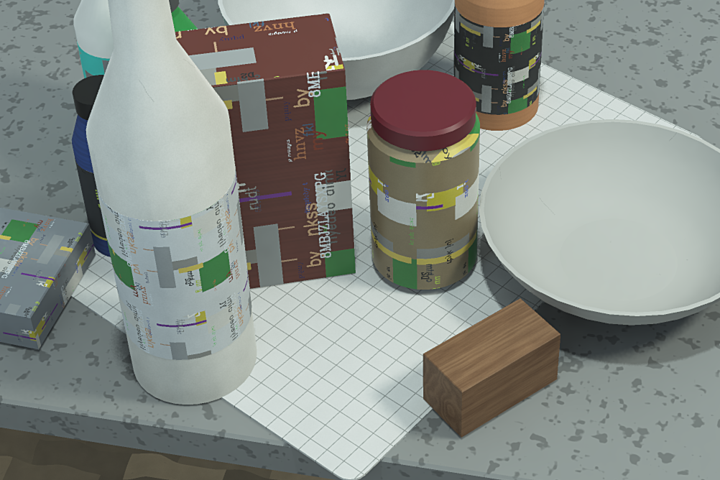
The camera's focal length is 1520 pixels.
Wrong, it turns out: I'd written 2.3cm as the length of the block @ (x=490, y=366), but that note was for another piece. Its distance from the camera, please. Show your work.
Actual span: about 8.7 cm
Endpoints: (428, 404), (553, 327)
Apparent span = sqrt((553 - 428)^2 + (404 - 327)^2) = 147 px
Distance = focal length * actual span / apparent span = 1520 * 8.7 / 147 = 90.0 cm
